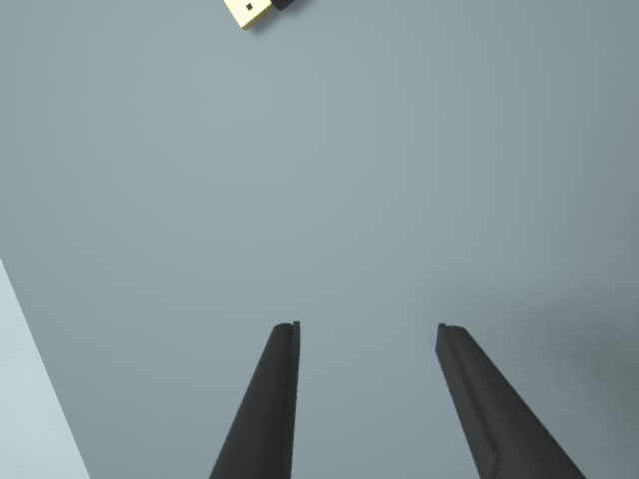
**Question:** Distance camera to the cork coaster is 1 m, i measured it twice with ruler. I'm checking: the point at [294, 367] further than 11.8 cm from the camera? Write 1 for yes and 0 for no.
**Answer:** 0

